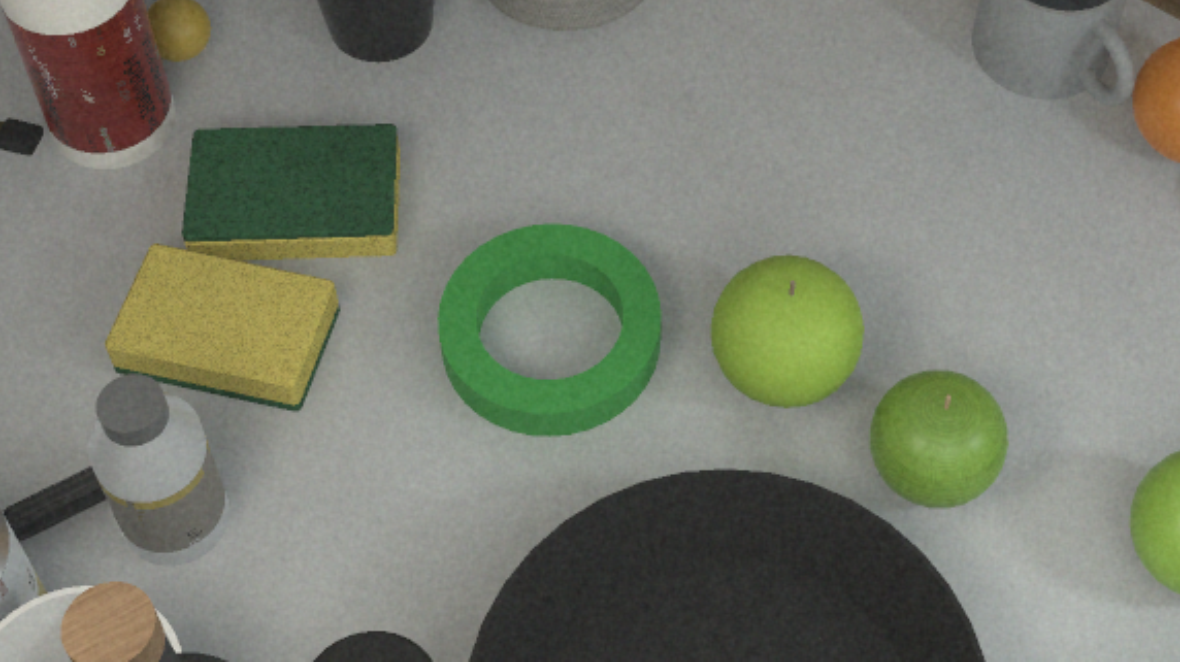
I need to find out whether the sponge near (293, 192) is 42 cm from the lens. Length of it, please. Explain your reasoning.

Distance ≈ 110.1 cm
Opposite edges: (185, 195), (400, 189)
Span in the image = √((400 - 185)² + (195 - 189)²) = 215 px
Focal length ≈ 2060 px
Real span = distance · span in the image / focal length = 110.1 · 215 / 2060 = 11.5 cm
